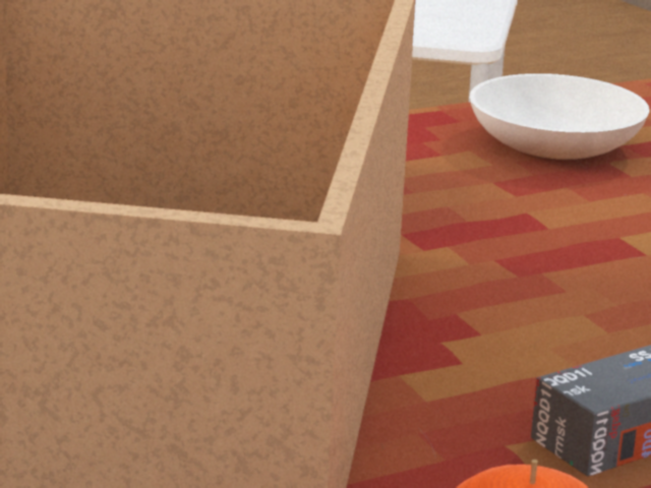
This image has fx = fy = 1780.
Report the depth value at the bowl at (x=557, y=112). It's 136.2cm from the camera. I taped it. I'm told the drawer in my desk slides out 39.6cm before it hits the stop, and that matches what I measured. 136.2cm.
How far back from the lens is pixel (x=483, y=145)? 131.6cm.
